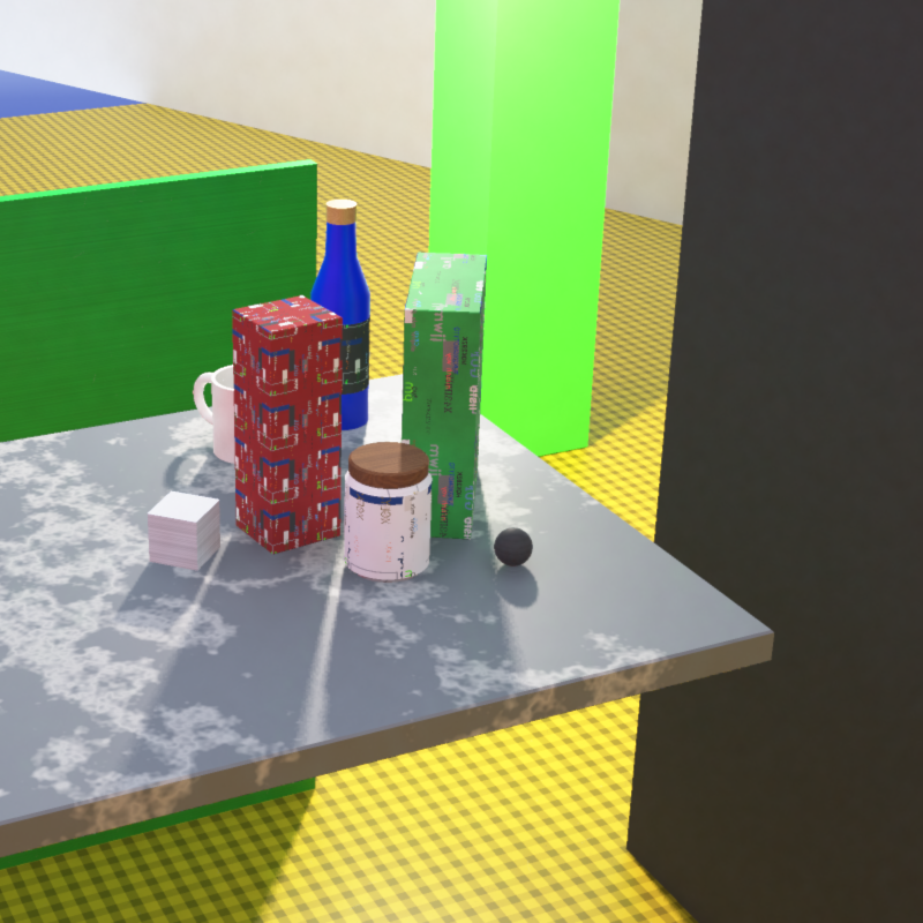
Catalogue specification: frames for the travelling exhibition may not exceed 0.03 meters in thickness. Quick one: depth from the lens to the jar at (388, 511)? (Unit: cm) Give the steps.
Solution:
True size ≈ 7.1 cm
Edge pixels: (345, 511), (430, 513)
Size in the image = √((430 − 345)² + (513 − 511)²) = 85 px
Focal length ≈ 1810 px
Distance from the camera = focal length × true size / size in the image = 1810 × 7.1 / 85 = 151.2 cm
